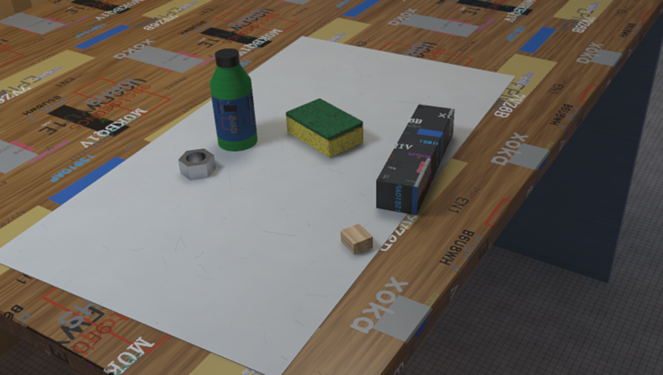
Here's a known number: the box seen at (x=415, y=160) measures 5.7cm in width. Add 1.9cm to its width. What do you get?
7.6cm

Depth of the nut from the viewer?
About 92.6cm

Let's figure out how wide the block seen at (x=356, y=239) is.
About 3cm

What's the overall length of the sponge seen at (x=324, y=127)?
About 10.3cm

